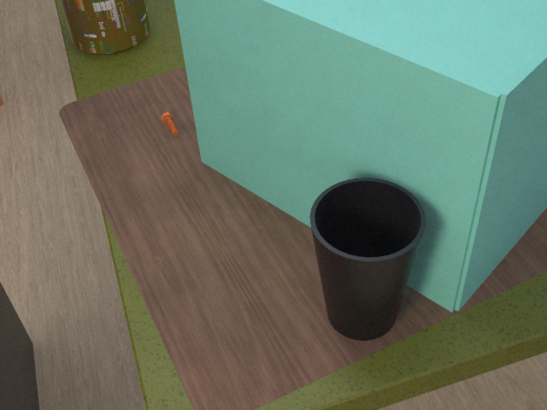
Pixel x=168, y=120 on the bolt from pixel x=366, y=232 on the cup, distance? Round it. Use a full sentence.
In the real scene, pixel x=168, y=120 on the bolt and pixel x=366, y=232 on the cup are separated by 26 cm, point to point.
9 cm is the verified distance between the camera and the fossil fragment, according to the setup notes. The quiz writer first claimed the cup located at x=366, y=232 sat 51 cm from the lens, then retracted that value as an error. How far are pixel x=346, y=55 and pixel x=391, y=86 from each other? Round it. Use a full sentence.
The distance from pixel x=346, y=55 to pixel x=391, y=86 is 3 cm.
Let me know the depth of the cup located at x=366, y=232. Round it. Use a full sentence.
The range from the camera to the cup located at x=366, y=232 is 49 cm.
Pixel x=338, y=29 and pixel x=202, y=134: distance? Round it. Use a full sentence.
The distance from pixel x=338, y=29 to pixel x=202, y=134 is 21 cm.
